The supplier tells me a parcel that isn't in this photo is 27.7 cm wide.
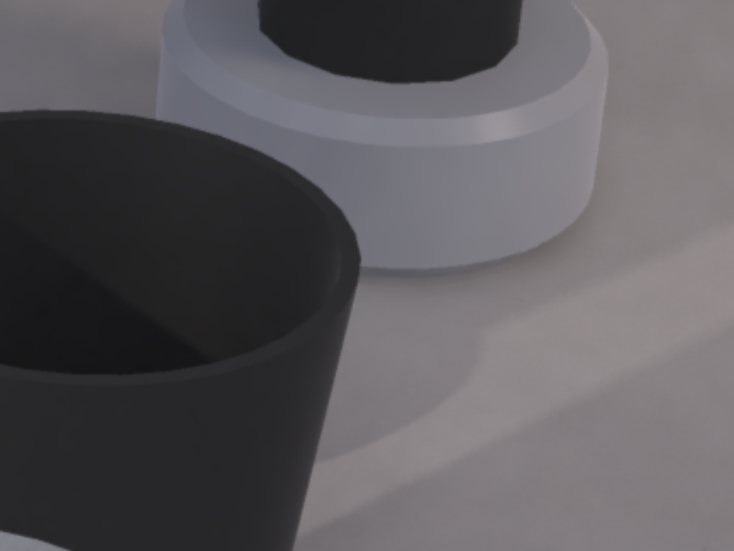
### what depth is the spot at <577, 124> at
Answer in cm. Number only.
90.1

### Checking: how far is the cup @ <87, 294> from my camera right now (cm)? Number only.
72.9

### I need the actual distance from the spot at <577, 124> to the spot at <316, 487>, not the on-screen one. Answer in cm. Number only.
11.3

